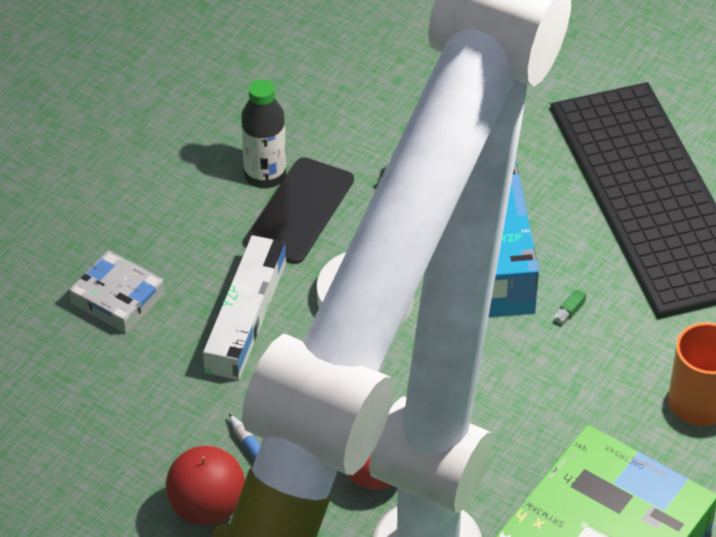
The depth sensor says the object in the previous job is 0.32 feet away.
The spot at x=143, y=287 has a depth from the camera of 9 feet.
